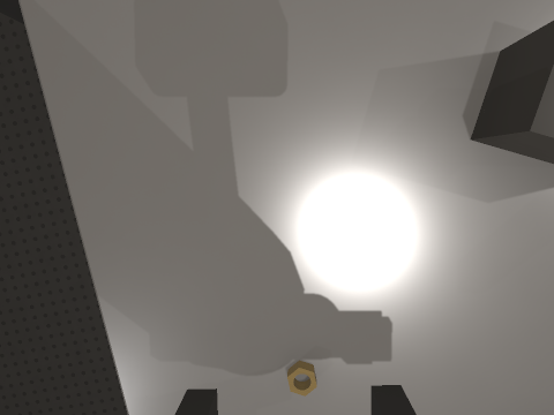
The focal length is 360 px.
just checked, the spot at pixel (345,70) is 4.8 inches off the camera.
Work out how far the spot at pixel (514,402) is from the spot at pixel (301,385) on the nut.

~3.1 inches

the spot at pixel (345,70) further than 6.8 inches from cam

nope

